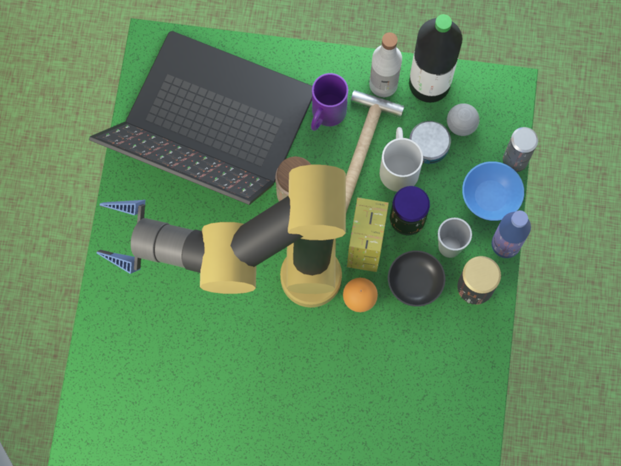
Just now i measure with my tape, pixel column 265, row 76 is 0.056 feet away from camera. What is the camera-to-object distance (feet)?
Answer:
0.056 feet can't be right. It looks like about 9.3 feet.
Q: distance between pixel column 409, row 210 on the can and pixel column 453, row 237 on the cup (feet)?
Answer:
Somewhere around 0.5 feet.
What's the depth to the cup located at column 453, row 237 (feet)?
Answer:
About 9 feet.
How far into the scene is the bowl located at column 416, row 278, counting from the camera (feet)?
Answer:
I'd estimate 8.9 feet.
